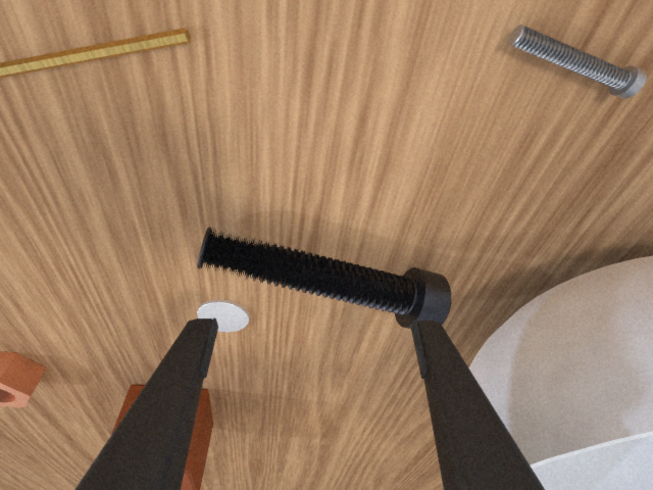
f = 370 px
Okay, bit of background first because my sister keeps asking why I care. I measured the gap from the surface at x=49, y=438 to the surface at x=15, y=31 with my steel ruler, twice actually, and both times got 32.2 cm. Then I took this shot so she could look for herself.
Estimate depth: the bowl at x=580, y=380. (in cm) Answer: 10 cm
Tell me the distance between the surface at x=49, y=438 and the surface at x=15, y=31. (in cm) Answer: 32.2 cm
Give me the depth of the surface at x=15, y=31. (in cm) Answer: 9.5 cm
